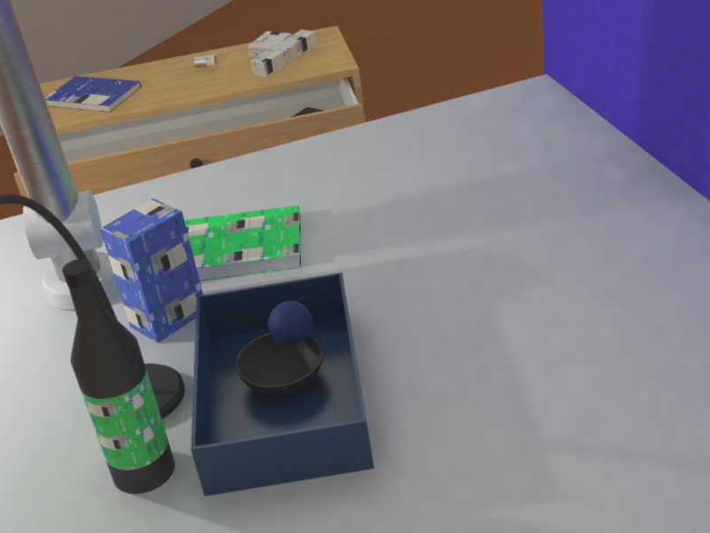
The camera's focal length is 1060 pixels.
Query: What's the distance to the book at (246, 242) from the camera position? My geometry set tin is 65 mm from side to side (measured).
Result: 1631 mm
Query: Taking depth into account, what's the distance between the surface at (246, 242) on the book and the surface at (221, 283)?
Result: 82 mm
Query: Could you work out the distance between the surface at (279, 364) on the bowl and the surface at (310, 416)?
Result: 111 mm
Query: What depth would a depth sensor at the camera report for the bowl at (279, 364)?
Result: 1403 mm
